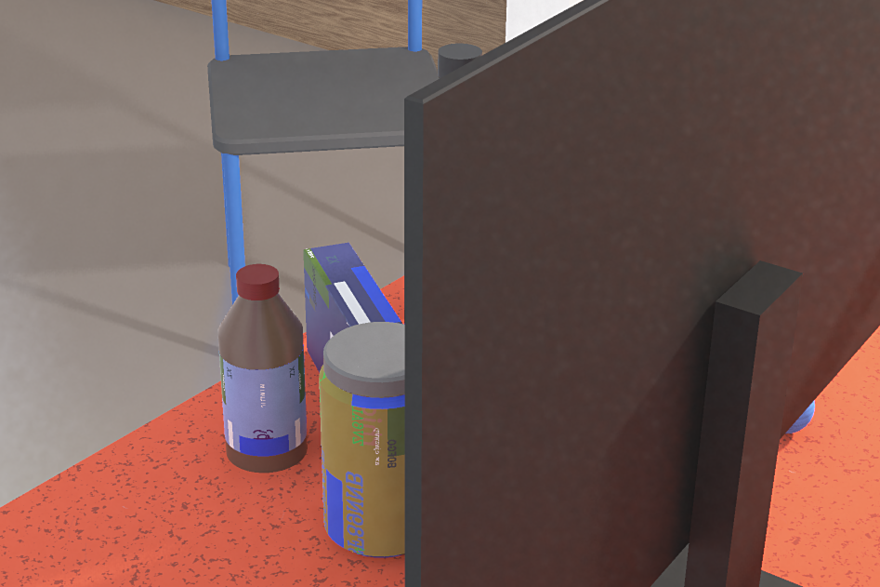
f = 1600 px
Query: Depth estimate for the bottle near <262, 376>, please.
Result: The z-distance from the camera to the bottle near <262, 376> is 113.5 cm.
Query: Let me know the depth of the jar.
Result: The distance between the lens and the jar is 103.8 cm.
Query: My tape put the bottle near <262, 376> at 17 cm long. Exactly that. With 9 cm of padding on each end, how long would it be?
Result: That comes to 35 cm.
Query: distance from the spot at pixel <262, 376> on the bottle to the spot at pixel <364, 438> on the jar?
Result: The vector from the spot at pixel <262, 376> on the bottle to the spot at pixel <364, 438> on the jar has a length of 13.9 cm.
